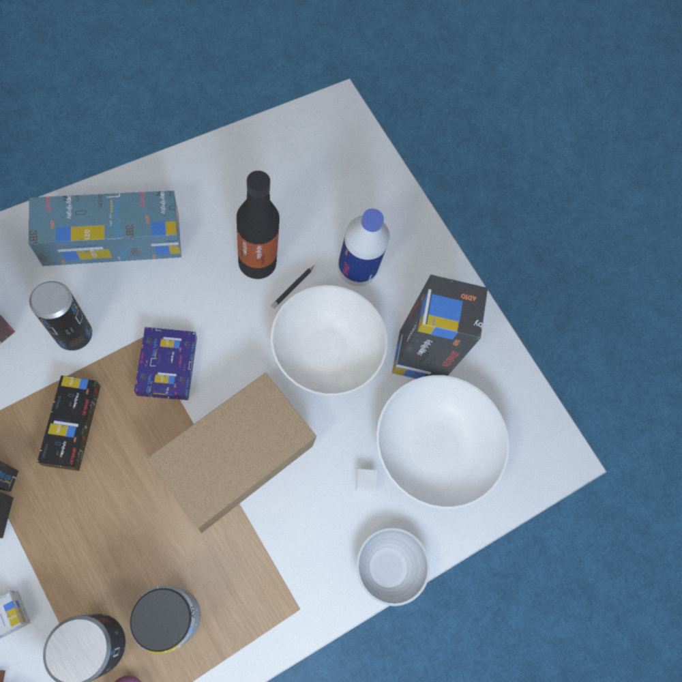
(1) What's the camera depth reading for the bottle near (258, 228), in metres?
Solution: 0.96 meters
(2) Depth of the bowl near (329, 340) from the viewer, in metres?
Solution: 1.08 meters
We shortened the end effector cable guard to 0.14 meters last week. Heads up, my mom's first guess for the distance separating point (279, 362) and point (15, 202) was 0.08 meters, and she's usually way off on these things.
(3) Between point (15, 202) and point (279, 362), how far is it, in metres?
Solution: 1.42 meters
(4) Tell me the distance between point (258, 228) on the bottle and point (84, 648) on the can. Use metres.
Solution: 0.55 meters
